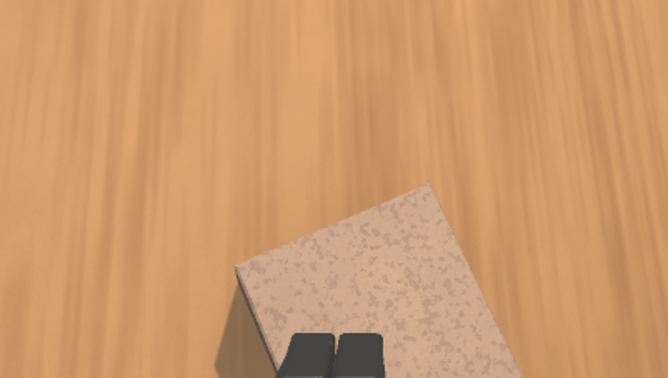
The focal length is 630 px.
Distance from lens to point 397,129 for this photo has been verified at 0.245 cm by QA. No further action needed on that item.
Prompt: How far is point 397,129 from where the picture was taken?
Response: 0.245 cm can't be right. It looks like about 0.245 m.

